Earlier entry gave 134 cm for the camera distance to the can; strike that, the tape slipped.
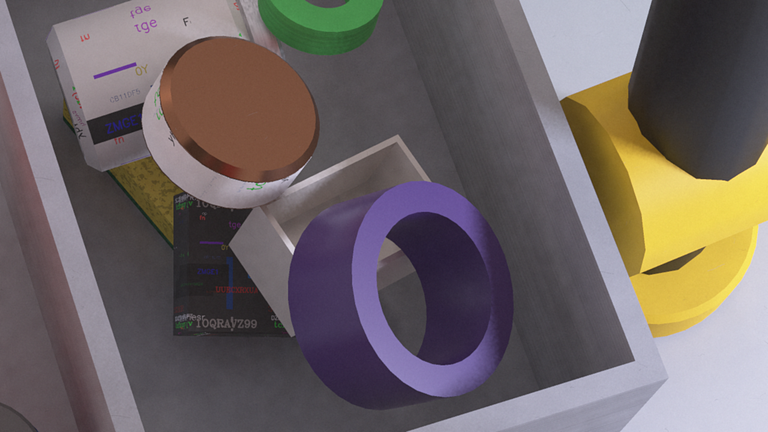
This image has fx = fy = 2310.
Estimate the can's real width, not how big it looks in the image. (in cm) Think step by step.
Depth ≈ 113.6 cm
Endpoints: (162, 70), (297, 174)
Apparent span = √((297 − 162)² + (174 − 70)²) = 170 px
Physical span = depth × apparent span / focal length = 113.6 × 170 / 2310 = 8.4 cm
